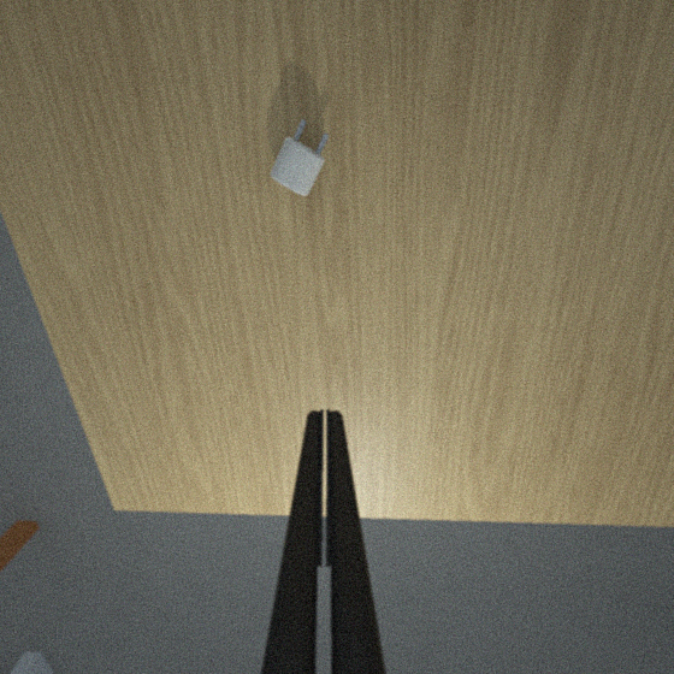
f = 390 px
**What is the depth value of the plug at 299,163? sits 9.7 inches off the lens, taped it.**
9.7 inches

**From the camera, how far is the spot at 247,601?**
51.5 inches

